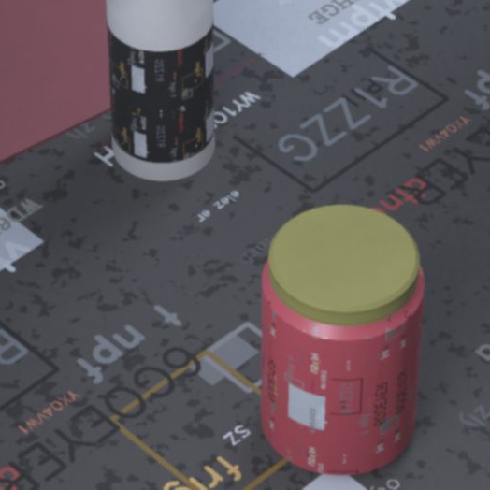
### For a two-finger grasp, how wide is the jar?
It's about 0.08 m across.

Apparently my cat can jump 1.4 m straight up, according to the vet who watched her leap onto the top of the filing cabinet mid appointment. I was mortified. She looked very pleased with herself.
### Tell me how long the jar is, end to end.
Somewhere around 0.15 m.

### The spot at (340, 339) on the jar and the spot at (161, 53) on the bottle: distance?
0.26 m

